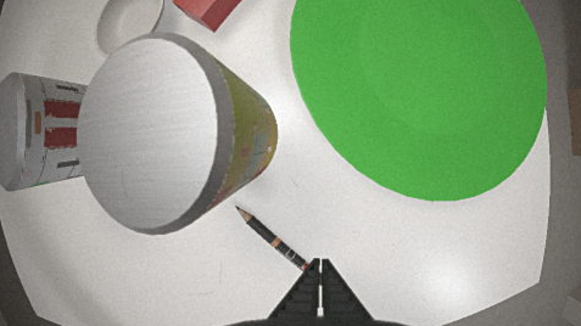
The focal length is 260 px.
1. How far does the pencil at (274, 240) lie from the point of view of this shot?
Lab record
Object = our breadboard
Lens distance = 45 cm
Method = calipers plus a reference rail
Approximately 18.3 cm.
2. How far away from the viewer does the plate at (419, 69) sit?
Looks like 16.6 cm.
